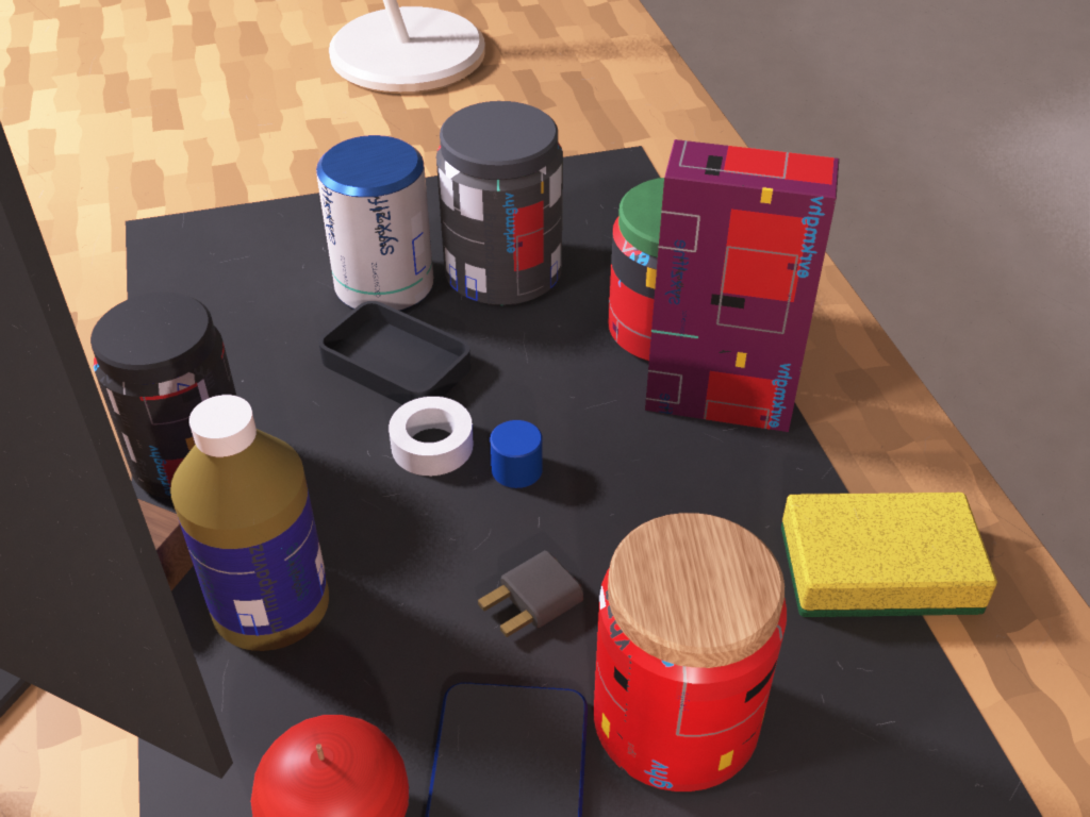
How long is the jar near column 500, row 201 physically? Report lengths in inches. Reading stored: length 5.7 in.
5.7 in
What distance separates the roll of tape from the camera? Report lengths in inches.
roughly 29.6 in
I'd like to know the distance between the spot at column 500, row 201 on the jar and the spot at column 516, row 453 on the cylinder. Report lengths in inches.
roughly 7.4 in
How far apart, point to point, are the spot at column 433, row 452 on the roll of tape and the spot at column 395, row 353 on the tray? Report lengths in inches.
roughly 4.7 in
